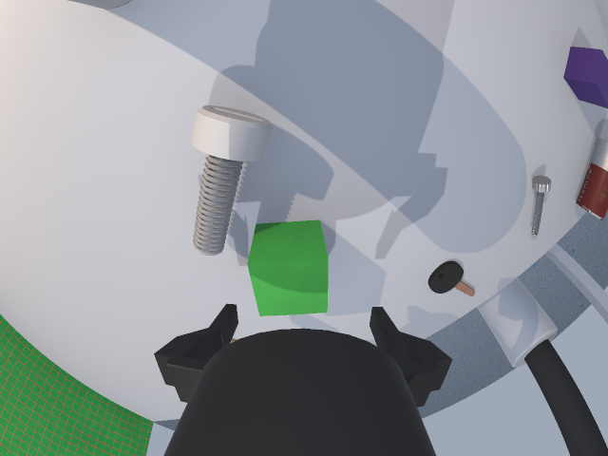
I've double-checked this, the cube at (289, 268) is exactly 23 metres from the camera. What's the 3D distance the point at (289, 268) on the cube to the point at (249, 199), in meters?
0.042 metres

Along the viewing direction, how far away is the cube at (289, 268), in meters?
I think there's been a mix-up: it looks like 0.105 metres, not 23 metres.

